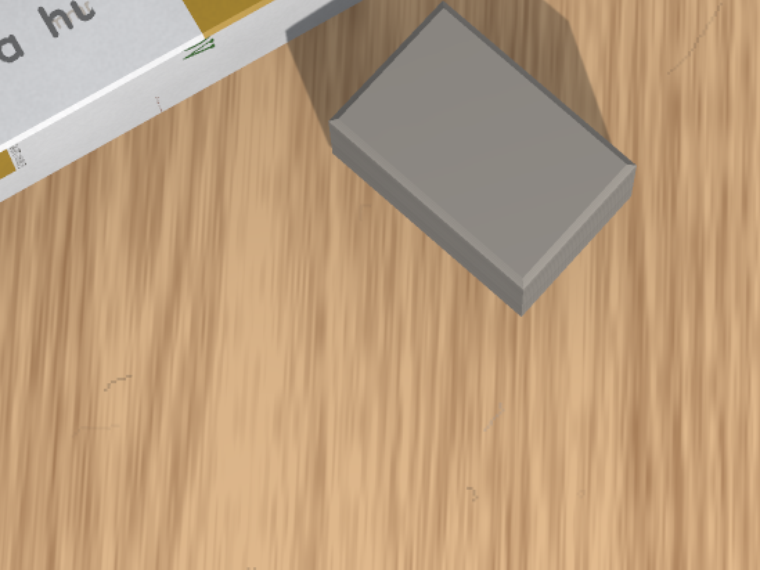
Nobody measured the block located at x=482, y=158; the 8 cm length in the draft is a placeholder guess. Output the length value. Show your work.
Depth ≈ 59.3 cm
Opposite edges: (379, 68), (584, 246)
Apparent span = √((584 - 379)² + (246 - 68)²) = 271 px
Focal length ≈ 3590 px
Actual span = depth × apparent span / focal length = 59.3 × 271 / 3590 = 4.5 cm
